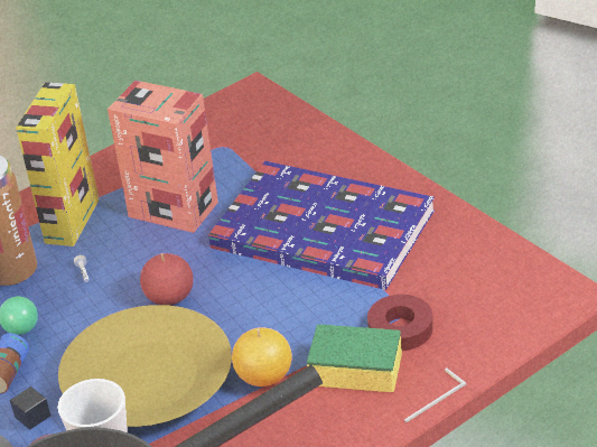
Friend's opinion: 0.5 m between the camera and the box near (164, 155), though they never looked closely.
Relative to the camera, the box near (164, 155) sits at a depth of 1.7 m.
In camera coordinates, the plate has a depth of 1.6 m.
